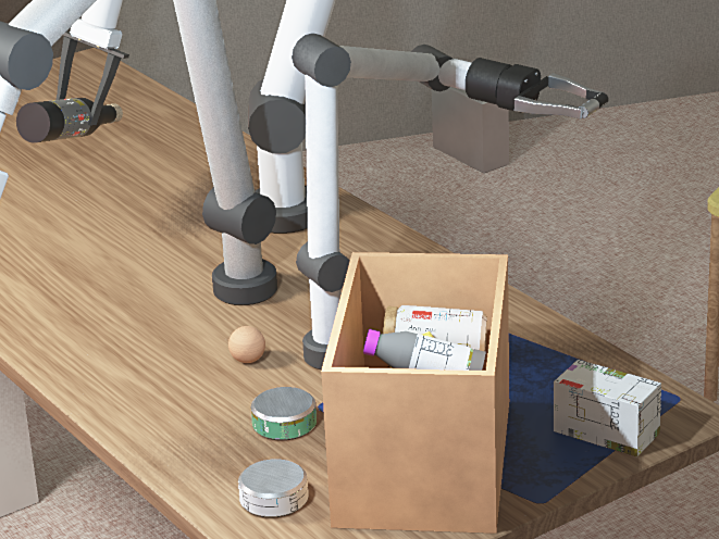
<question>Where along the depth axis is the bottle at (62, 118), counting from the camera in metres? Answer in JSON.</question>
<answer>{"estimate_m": 3.03}</answer>
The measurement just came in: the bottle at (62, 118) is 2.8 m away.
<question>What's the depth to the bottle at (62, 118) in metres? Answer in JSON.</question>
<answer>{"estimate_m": 2.8}</answer>
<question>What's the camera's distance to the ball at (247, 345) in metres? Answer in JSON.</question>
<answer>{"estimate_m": 2.57}</answer>
